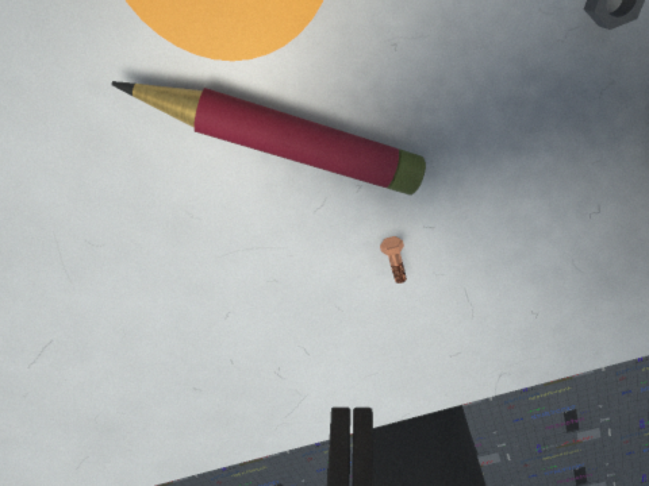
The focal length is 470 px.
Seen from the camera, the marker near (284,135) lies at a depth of 0.175 m.
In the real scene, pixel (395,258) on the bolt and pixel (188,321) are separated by 0.111 m, point to point.
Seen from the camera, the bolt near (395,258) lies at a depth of 0.215 m.
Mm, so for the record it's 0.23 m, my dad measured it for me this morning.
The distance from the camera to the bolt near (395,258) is 0.23 m.
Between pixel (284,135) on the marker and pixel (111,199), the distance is 0.092 m.
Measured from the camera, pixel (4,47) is 0.187 m away.
